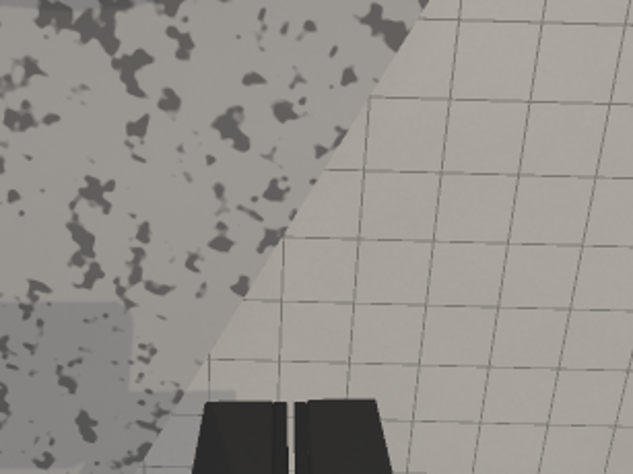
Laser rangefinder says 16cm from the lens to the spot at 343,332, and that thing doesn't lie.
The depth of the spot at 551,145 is 14.6cm.
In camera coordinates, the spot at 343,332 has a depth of 16cm.
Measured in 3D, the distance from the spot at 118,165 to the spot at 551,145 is 6.3cm.
